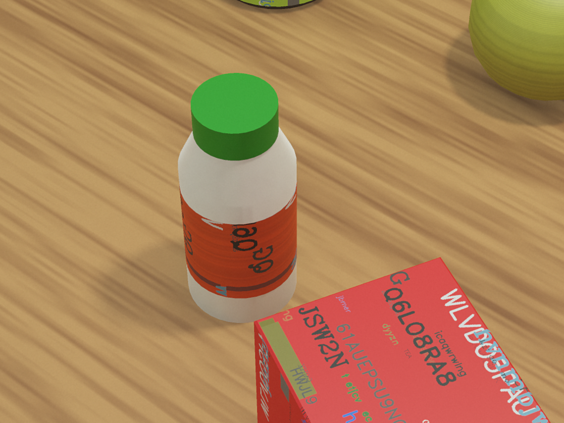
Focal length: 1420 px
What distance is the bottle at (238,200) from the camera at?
In camera coordinates, the bottle at (238,200) has a depth of 492 millimeters.
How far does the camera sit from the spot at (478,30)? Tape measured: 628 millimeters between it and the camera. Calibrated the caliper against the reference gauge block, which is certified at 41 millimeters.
The spot at (478,30) sits 628 millimeters from the camera.
